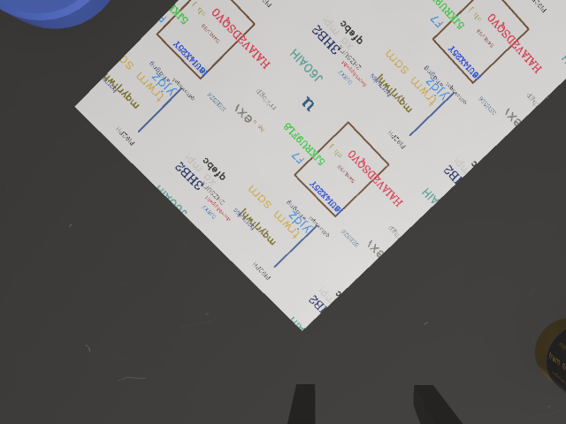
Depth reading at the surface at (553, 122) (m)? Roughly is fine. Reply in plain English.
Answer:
Seen from the camera, the surface at (553, 122) lies at a depth of 0.3 m.
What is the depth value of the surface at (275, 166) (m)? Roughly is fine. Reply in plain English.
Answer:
The surface at (275, 166) is at a depth of 0.31 m.
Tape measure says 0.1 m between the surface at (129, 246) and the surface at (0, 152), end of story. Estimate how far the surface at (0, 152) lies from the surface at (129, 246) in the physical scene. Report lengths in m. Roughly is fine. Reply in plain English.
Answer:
The vector from the surface at (129, 246) to the surface at (0, 152) has a length of 0.1 m.
